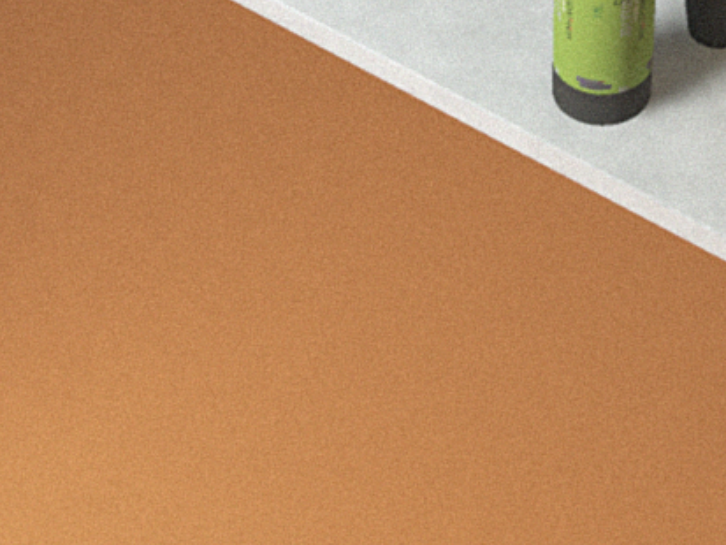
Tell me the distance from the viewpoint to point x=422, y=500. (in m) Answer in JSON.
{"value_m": 3.8}
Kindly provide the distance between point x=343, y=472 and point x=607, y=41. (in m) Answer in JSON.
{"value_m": 0.77}
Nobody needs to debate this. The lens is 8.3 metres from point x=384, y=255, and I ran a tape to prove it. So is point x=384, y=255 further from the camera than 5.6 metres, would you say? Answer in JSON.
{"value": true}
